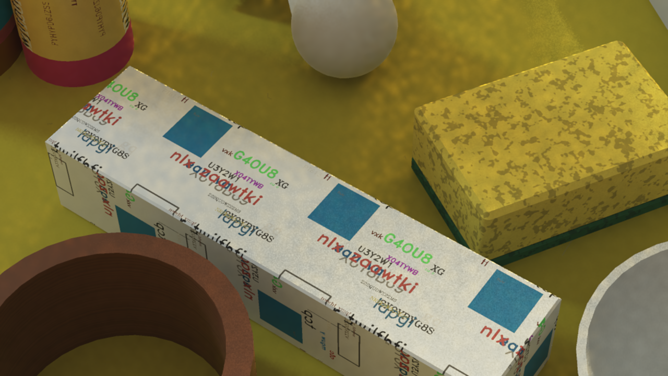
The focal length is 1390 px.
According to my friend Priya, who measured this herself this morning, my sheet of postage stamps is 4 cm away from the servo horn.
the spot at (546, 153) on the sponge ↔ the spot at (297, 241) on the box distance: 9.6 cm
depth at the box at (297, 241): 46.5 cm
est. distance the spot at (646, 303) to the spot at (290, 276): 12.2 cm
